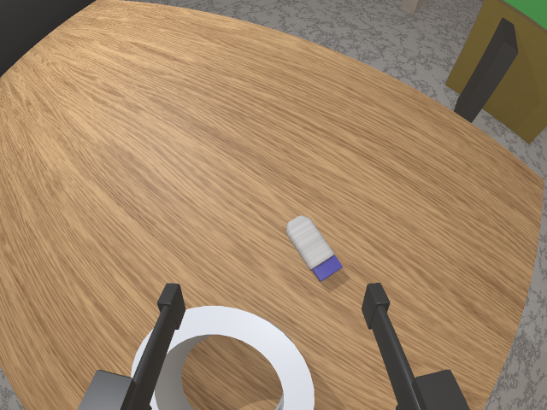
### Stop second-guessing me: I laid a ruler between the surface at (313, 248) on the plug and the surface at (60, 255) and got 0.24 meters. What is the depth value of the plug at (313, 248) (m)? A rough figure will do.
Around 0.2 meters.

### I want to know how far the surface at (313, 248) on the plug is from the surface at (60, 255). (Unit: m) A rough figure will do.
0.24 meters.

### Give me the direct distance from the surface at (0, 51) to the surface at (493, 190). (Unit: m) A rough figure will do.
Around 0.98 meters.

